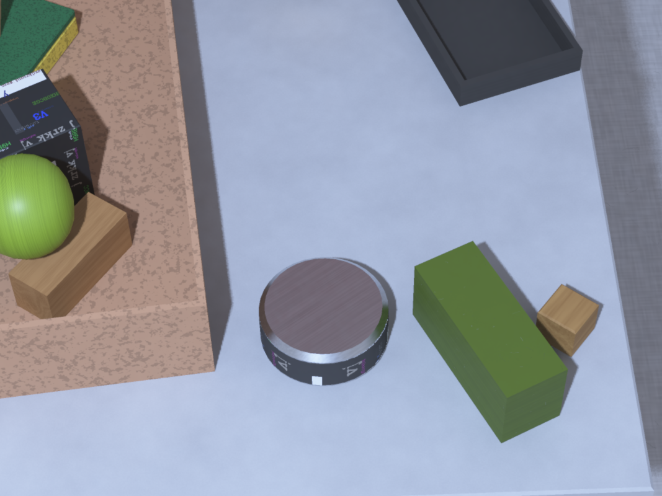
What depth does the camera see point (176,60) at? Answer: Around 45.6 in.
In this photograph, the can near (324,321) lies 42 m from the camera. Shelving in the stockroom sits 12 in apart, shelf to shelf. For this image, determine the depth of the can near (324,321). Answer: That 42 m doesn't fit this picture. I'd estimate 42 in.
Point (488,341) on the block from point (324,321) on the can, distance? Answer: Around 4.3 in.
